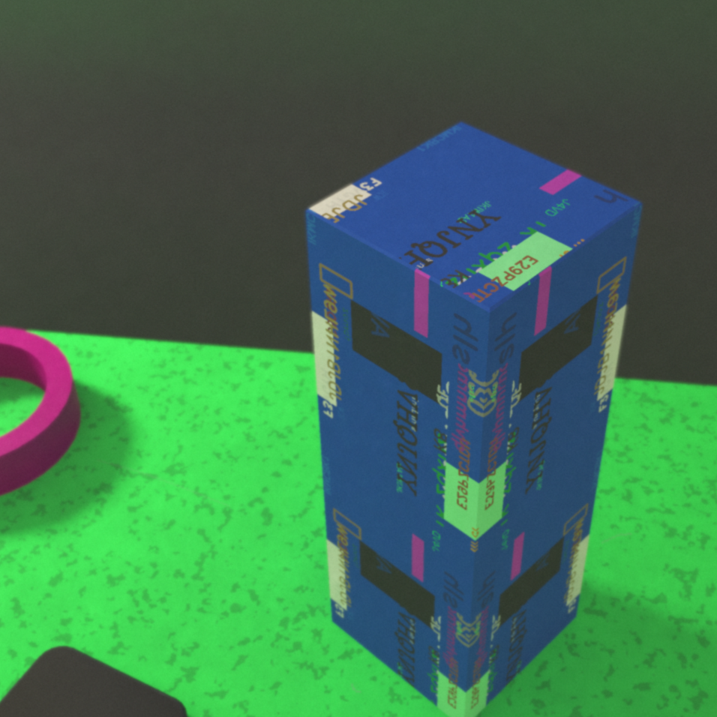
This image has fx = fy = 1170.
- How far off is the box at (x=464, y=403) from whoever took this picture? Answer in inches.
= 13.5
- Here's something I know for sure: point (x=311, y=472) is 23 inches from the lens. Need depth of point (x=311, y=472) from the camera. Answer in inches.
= 23
